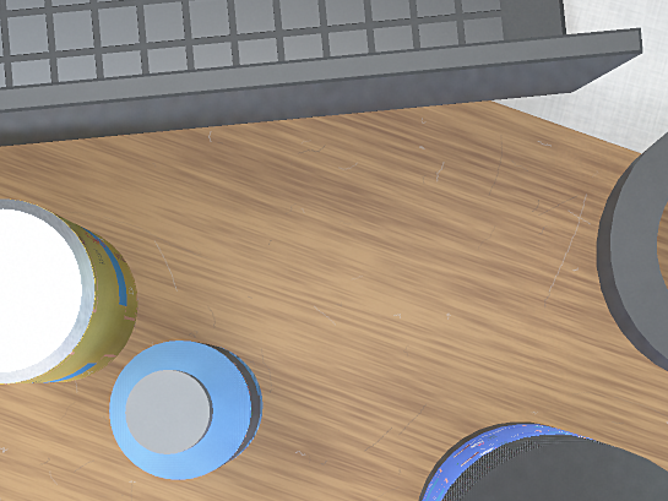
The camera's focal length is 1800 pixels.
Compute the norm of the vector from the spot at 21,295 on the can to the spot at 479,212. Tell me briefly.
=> The distance is about 0.21m.
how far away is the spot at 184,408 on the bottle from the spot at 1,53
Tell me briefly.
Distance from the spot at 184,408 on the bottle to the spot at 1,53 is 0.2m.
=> You said it's 0.2m.
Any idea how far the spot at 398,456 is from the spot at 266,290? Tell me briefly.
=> I get 0.09m.
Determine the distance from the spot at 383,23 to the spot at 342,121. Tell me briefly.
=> I get 0.04m.
